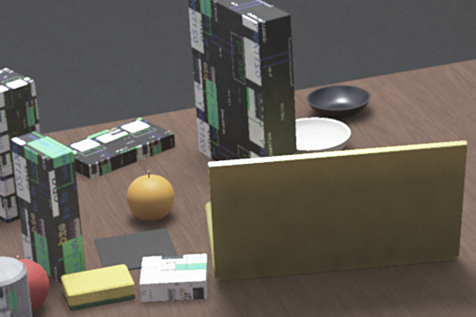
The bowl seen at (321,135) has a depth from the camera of 2.71 metres.
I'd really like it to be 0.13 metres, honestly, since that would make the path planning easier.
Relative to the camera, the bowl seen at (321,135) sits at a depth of 2.71 metres.
